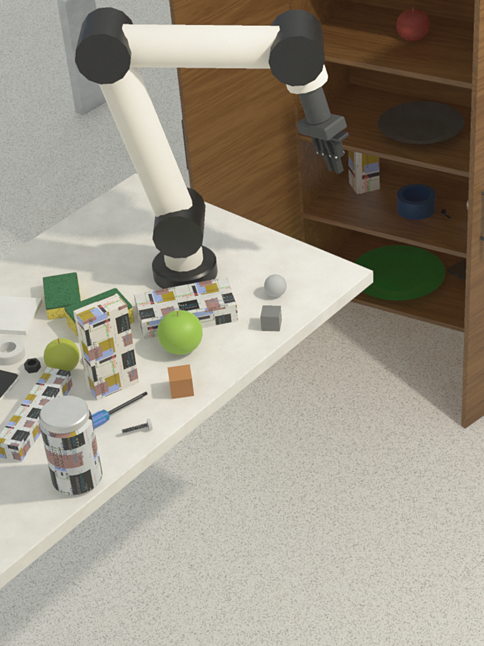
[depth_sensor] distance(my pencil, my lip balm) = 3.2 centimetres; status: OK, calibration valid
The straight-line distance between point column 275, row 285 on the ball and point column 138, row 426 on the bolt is 42 centimetres.
